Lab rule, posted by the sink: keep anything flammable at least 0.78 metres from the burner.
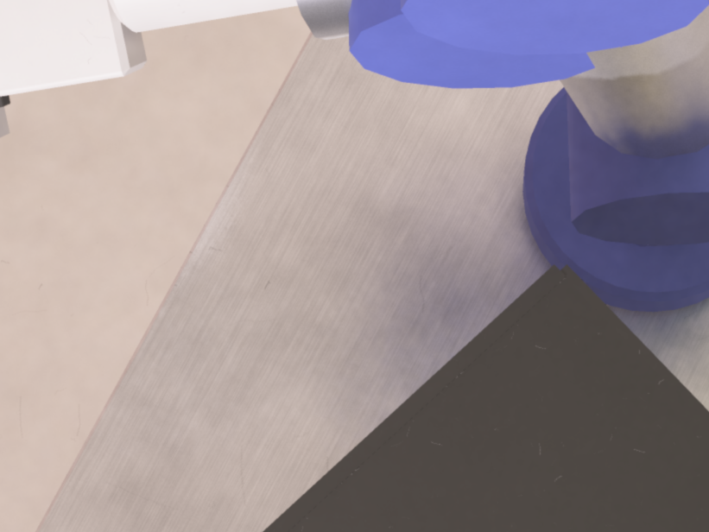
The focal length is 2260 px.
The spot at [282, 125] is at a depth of 1.226 metres.
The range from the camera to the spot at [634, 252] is 1.167 metres.
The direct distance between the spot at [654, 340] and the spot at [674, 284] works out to 0.043 metres.
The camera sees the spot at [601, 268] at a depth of 1.166 metres.
